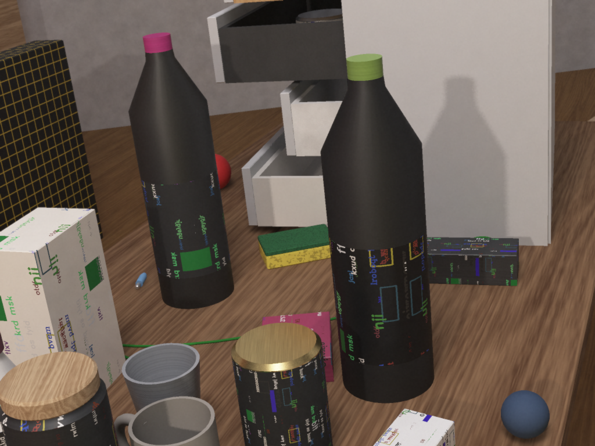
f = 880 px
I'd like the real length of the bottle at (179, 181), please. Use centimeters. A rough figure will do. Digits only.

32

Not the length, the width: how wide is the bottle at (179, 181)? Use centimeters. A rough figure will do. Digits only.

8

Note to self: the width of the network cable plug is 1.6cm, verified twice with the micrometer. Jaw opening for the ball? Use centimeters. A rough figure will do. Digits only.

4

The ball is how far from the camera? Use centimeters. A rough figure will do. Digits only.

72

